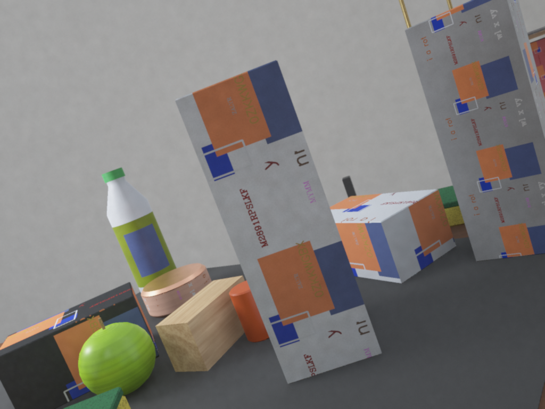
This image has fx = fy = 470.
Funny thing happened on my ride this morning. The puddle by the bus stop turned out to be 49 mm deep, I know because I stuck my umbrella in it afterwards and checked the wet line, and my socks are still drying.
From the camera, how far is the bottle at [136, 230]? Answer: 654 mm
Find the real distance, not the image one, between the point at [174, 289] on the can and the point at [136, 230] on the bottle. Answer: 152 mm
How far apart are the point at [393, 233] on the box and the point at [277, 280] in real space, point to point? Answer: 143 mm
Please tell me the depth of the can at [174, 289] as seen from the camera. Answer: 539 mm
